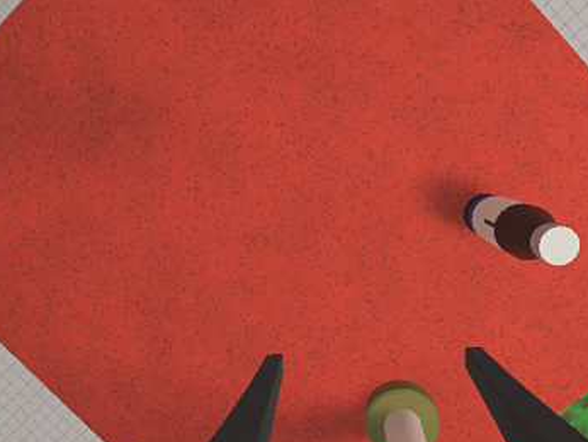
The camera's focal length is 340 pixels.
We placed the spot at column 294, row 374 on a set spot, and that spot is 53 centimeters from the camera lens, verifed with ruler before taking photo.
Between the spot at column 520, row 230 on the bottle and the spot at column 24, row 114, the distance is 65 centimeters.
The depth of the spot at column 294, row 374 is 53 centimeters.
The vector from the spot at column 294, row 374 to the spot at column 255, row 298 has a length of 13 centimeters.
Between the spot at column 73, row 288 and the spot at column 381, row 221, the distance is 46 centimeters.
